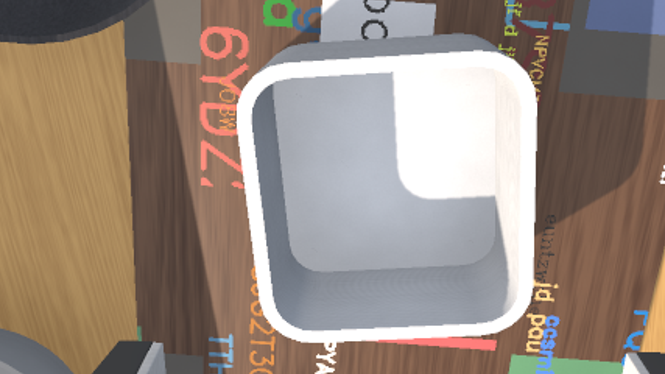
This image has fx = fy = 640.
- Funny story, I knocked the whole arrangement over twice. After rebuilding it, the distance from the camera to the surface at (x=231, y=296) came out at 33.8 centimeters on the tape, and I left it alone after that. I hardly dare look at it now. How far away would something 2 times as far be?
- It works out to 67.6 centimeters.
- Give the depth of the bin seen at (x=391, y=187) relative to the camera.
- Depth: 30.9 centimeters.
